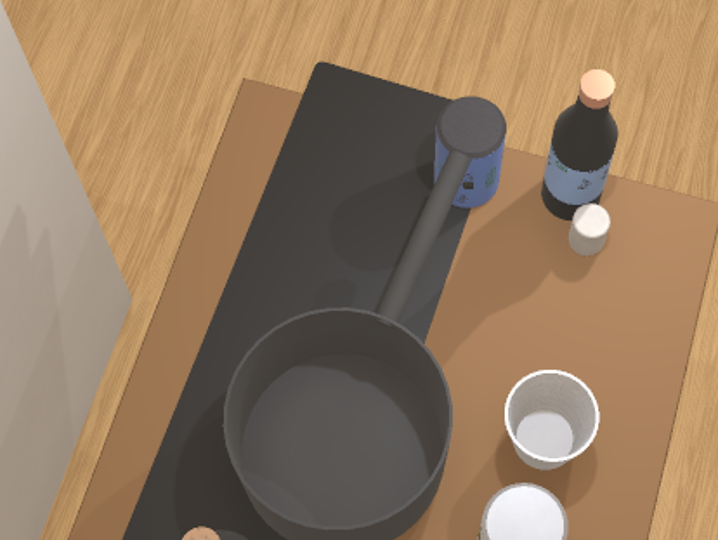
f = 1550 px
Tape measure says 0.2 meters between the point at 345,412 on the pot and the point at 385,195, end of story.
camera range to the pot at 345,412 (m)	1.3
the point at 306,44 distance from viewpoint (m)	2.3
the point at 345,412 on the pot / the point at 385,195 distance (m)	0.2
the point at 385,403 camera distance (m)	1.3
